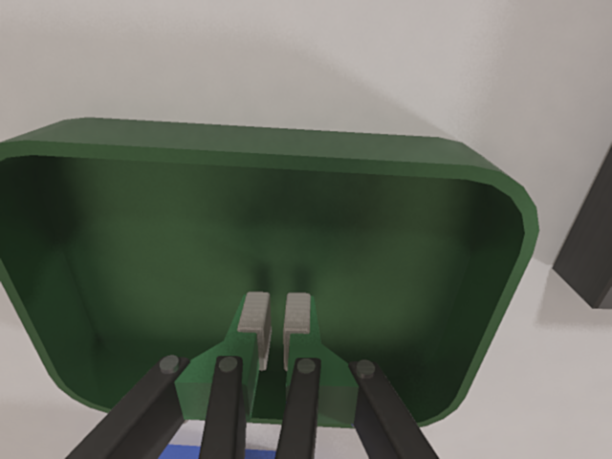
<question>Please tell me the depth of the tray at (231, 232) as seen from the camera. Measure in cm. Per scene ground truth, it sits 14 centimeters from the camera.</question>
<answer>14 centimeters</answer>
